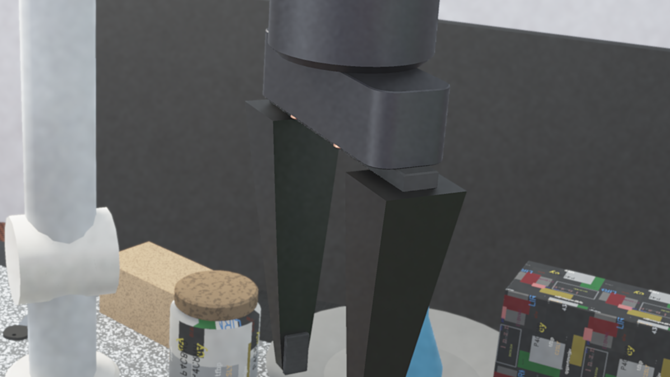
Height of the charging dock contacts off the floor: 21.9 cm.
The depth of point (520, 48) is 130.1 cm.
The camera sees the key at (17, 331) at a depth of 106.7 cm.
